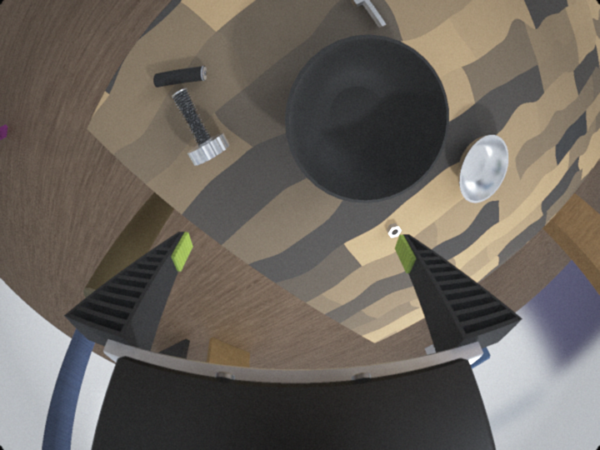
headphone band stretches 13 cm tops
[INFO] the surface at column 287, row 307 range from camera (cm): 150.4
